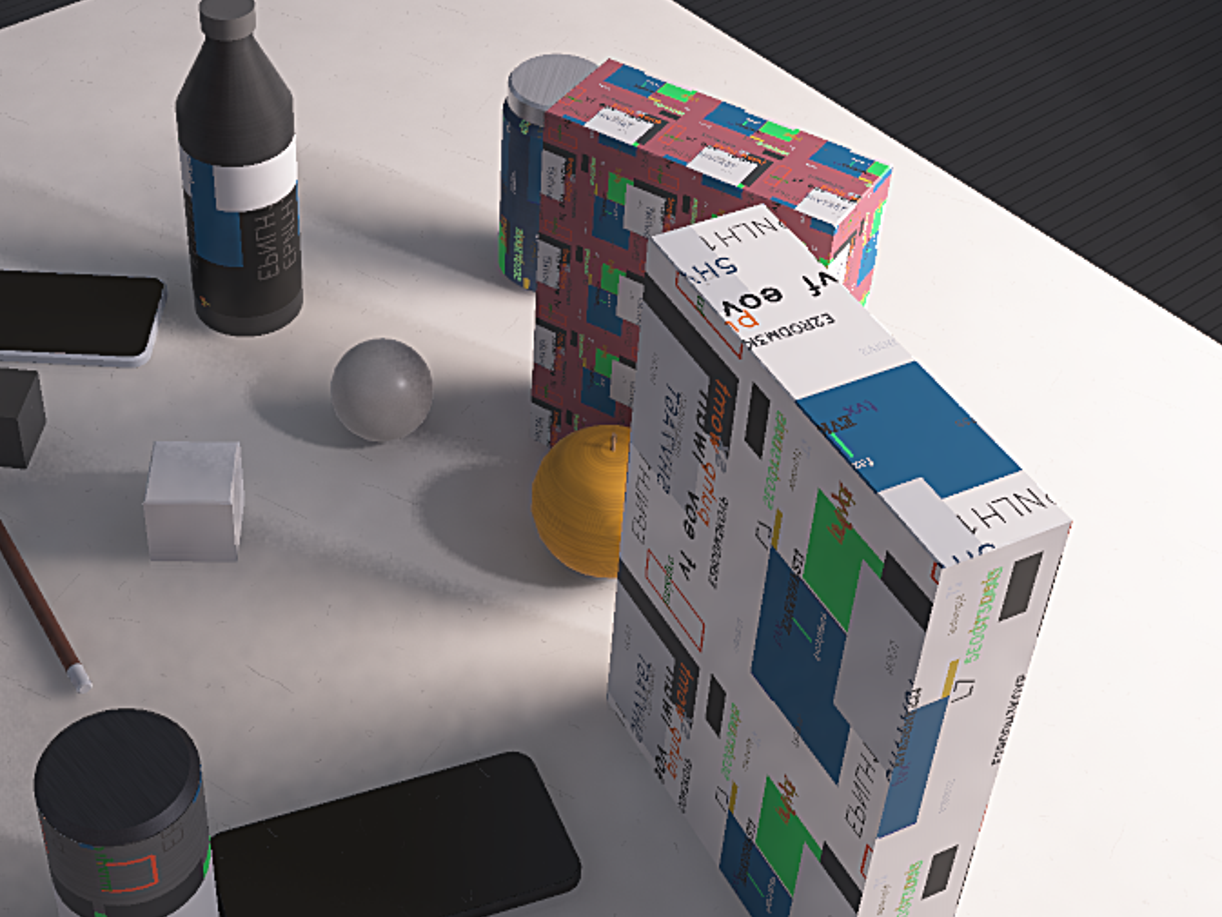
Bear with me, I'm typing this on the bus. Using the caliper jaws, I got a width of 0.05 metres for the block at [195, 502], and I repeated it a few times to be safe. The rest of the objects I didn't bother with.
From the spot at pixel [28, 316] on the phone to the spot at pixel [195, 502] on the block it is 0.22 metres.
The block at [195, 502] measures 0.05 metres across.
